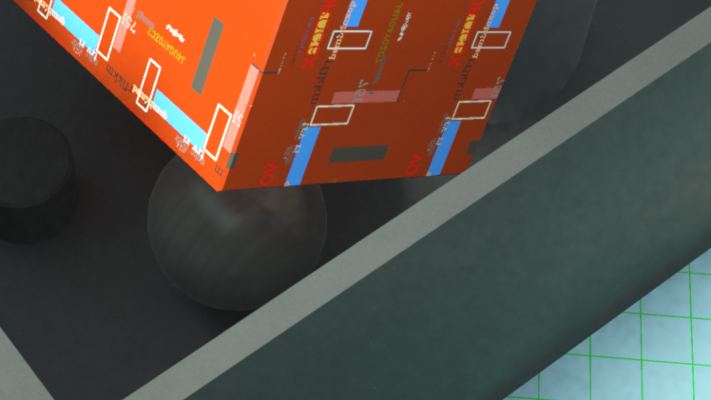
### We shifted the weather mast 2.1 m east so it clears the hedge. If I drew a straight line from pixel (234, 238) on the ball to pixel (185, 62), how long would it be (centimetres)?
8.4

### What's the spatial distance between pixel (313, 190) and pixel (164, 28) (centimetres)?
9.9

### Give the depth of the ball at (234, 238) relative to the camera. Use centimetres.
55.3

